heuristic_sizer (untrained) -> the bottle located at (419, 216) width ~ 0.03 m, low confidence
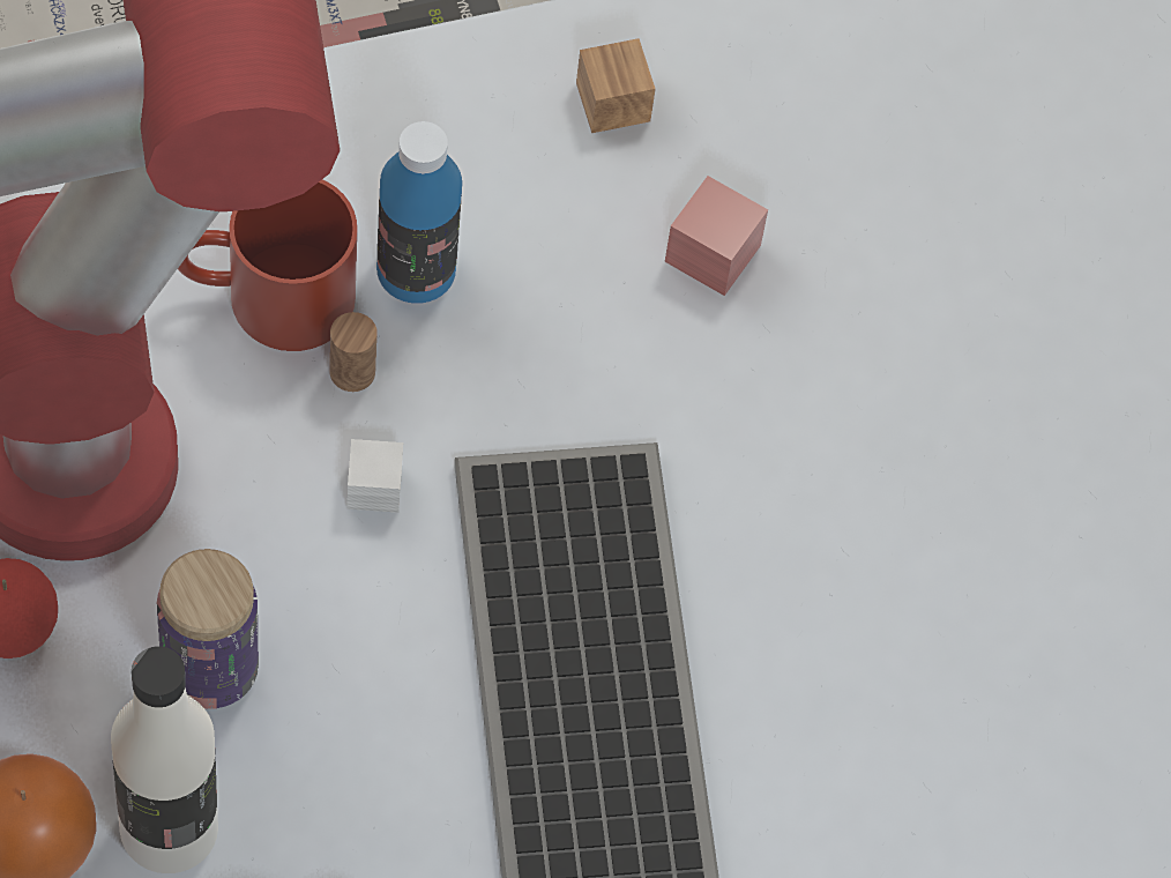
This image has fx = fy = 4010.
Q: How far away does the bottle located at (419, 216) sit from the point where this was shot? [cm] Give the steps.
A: Actual size ≈ 5.1 cm
Edges: (379, 210), (460, 214)
Size in the image = sqrt((460 - 379)^2 + (214 - 210)^2) = 81 px
Depth = focal length * actual size / size in the image = 4010 * 5.1 / 81 = 252.5 cm
